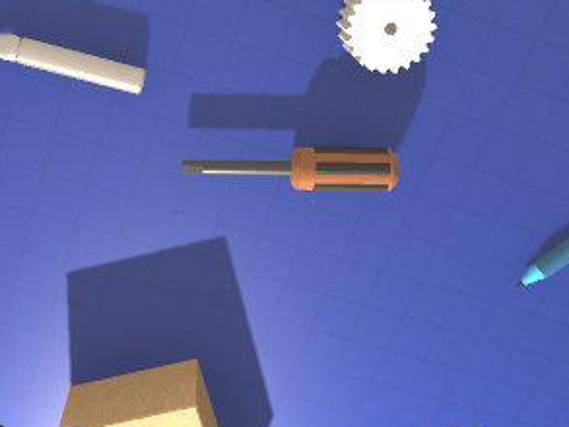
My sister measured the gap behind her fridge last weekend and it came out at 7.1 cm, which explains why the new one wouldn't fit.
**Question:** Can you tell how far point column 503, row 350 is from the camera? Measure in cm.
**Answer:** 40.5

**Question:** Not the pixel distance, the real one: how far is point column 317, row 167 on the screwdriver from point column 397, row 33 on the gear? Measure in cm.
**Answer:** 7

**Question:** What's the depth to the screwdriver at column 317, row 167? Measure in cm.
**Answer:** 32.4

